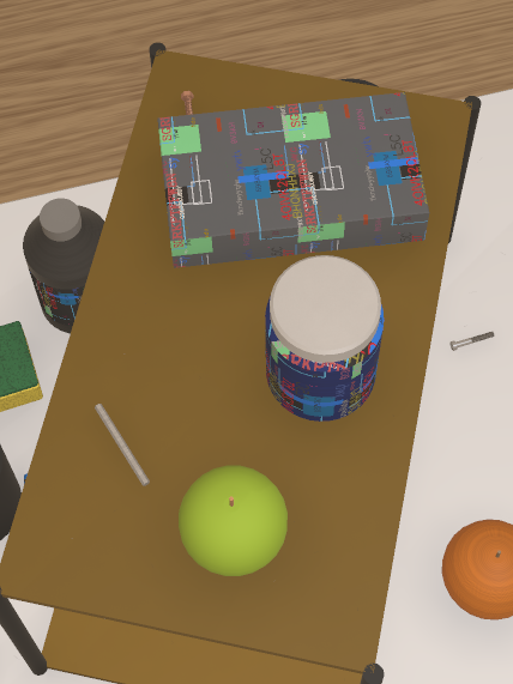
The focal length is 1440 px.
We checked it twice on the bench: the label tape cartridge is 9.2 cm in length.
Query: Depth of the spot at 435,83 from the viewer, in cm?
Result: Around 221.9 cm.
